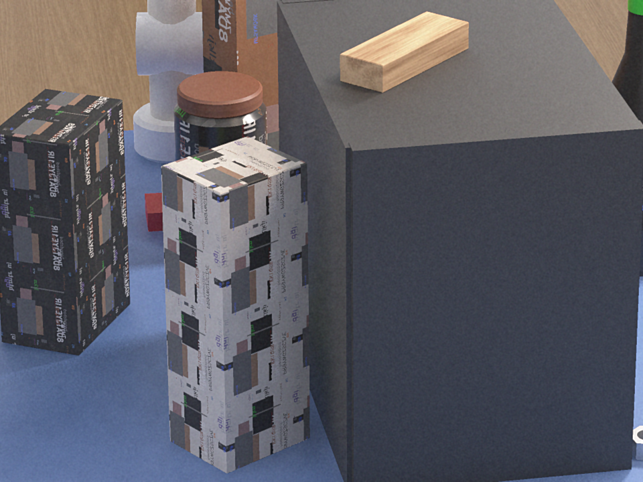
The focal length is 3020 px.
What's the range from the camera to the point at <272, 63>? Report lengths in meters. 2.44
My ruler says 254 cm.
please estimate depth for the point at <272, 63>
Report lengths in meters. 2.54
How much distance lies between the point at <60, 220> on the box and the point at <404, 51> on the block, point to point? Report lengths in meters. 0.33
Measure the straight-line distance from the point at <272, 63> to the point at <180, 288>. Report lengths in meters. 0.43
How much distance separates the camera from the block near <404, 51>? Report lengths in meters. 2.15
